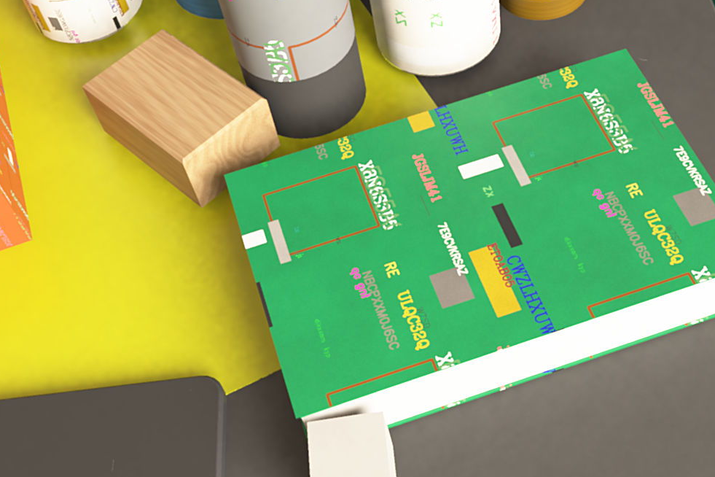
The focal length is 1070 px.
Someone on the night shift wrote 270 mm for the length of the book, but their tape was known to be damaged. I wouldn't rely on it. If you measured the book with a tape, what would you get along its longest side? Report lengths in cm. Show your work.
Distance ≈ 45.7 cm
Opposite edges: (265, 314), (708, 175)
Size in pixels = √((708 - 265)² + (314 - 175)²) = 464 px
Actual size = distance · size in pixels / focal length = 45.7 · 464 / 1070 = 19.8 cm
